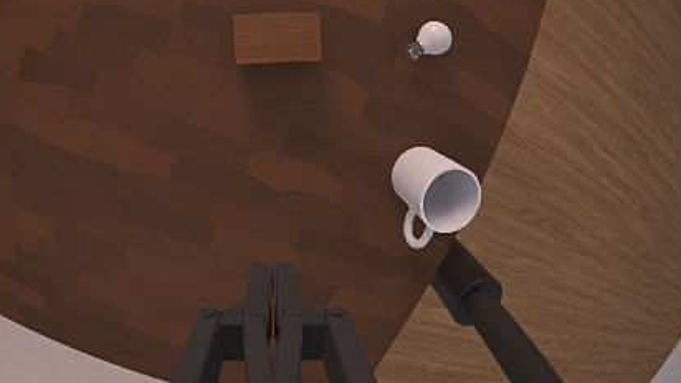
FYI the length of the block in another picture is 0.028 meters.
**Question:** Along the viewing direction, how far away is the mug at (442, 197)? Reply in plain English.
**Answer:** The distance between the lens and the mug at (442, 197) is 0.445 meters.

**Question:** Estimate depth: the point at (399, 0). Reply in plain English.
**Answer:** Seen from the camera, the point at (399, 0) lies at a depth of 0.382 meters.

